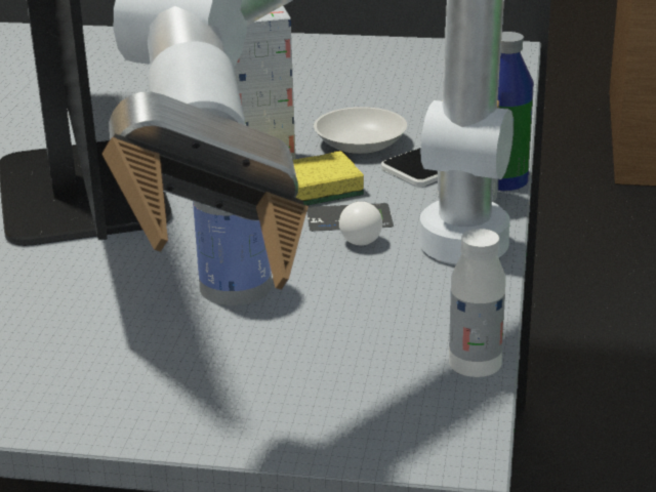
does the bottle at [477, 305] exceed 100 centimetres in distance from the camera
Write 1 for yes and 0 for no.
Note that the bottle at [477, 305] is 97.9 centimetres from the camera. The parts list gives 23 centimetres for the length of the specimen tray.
0
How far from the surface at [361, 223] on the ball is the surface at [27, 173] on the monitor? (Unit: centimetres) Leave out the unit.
37.8
